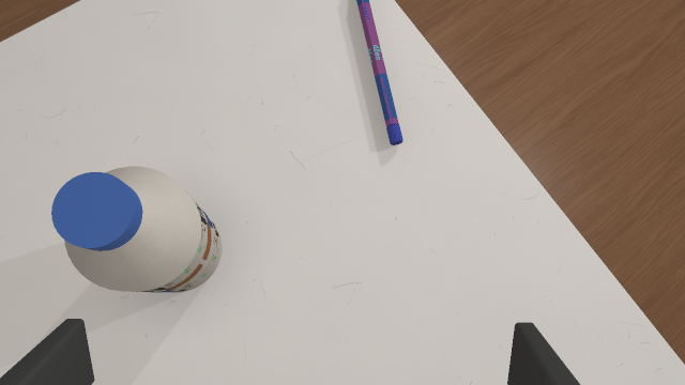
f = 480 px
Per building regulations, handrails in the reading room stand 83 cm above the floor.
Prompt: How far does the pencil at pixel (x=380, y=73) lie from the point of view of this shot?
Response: About 38.7 cm from the camera.

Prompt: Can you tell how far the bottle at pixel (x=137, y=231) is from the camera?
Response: Its depth is about 20.6 cm.

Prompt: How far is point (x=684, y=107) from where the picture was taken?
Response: Roughly 123.3 cm from the viewpoint.

